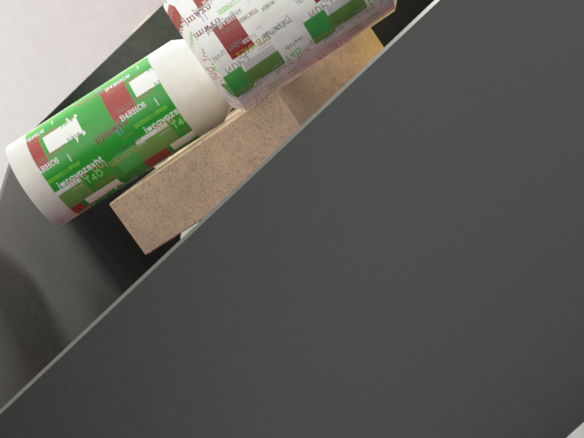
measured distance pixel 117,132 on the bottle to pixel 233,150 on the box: 9 cm.
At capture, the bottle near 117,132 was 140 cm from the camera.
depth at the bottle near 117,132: 140 cm.
